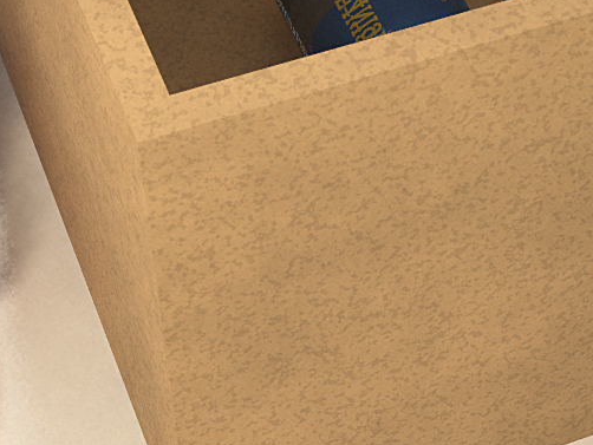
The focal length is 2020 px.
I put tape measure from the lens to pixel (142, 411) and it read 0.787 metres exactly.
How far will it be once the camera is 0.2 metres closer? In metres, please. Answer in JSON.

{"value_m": 0.587}

